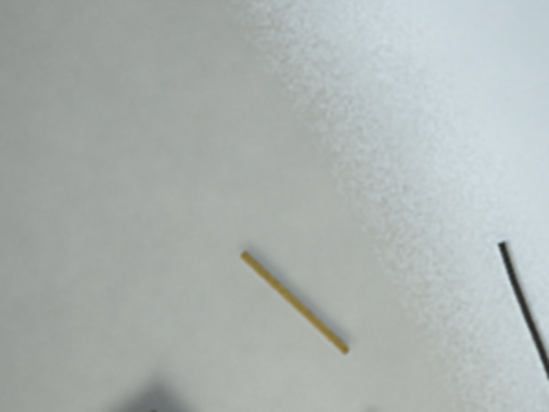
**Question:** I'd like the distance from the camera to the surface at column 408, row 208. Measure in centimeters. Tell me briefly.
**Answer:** It's roughly 32.2 cm from the lens.

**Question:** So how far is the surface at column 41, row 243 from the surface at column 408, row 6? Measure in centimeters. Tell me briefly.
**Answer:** It comes to 23.4 cm.

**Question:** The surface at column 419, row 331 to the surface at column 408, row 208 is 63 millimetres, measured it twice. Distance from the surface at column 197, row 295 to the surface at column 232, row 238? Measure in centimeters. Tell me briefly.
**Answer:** 3.3 cm

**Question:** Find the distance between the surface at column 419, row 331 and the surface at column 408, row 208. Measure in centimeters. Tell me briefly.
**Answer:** Based on your figure, 6.3 cm.

